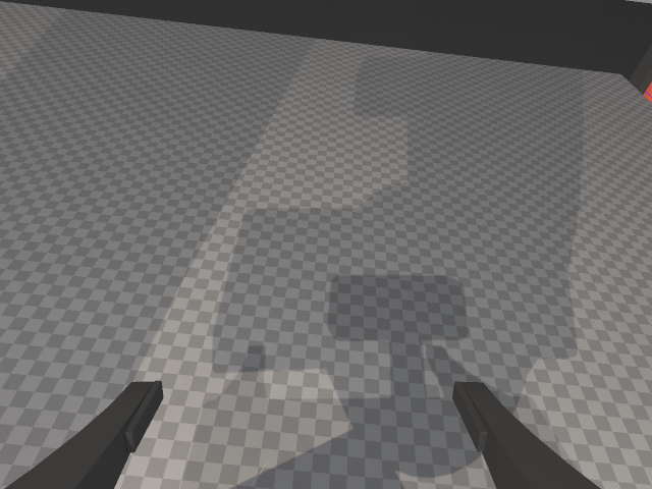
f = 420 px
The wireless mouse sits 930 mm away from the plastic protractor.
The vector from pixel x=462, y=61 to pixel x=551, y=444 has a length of 550 mm.
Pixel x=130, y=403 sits 110 mm from the camera.
